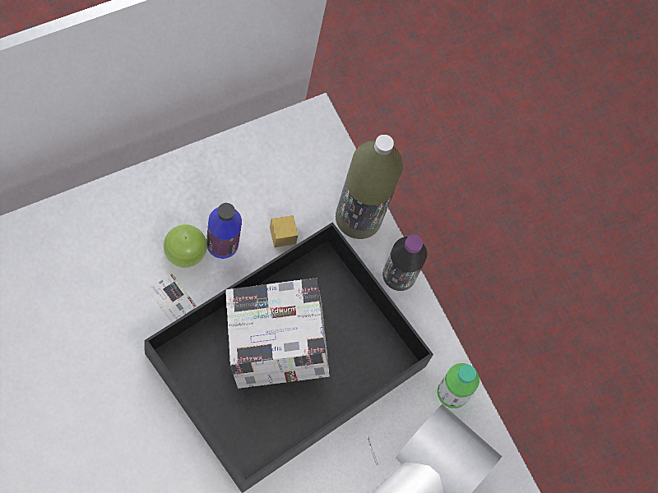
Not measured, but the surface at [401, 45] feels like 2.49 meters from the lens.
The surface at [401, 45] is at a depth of 3.5 meters.
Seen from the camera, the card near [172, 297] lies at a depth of 2.41 meters.
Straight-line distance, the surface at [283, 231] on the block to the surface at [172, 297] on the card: 0.23 meters.
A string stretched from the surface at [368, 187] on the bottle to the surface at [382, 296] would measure 0.22 meters.
